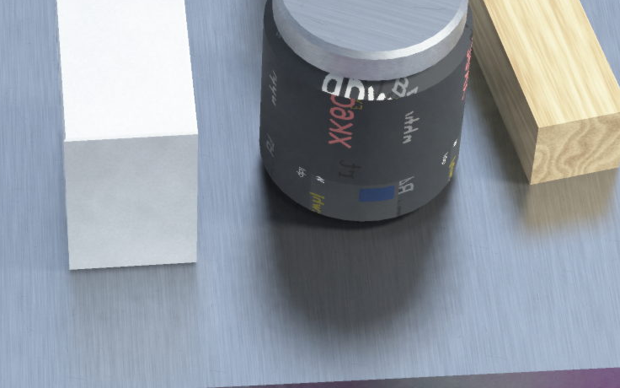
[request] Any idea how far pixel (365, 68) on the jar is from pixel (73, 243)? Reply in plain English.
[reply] Straight-line distance, pixel (365, 68) on the jar to pixel (73, 243): 12.7 cm.
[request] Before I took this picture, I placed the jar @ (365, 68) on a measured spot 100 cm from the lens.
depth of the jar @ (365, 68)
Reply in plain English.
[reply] Measured from the camera, the jar @ (365, 68) is 100 cm away.
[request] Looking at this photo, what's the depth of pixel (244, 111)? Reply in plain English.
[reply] Pixel (244, 111) is at a depth of 110 cm.
